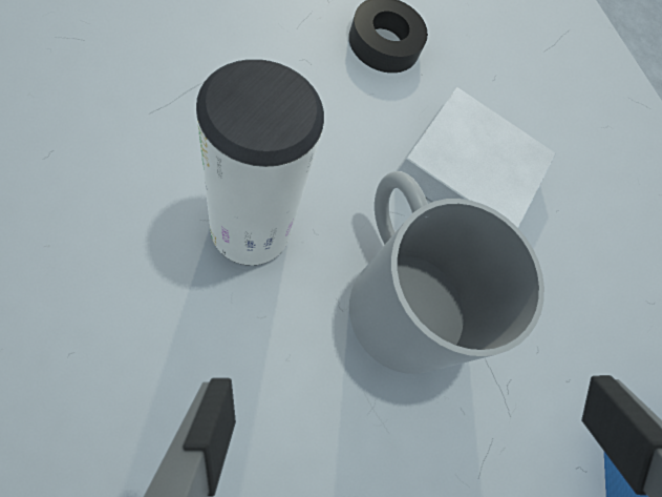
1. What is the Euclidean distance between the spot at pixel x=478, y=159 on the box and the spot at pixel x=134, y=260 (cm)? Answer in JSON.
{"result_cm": 25}
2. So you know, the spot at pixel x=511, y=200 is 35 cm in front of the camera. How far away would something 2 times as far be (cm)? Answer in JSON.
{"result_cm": 70}
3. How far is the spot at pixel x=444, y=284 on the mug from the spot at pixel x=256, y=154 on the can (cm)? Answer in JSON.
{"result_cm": 20}
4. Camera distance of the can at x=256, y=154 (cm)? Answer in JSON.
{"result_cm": 19}
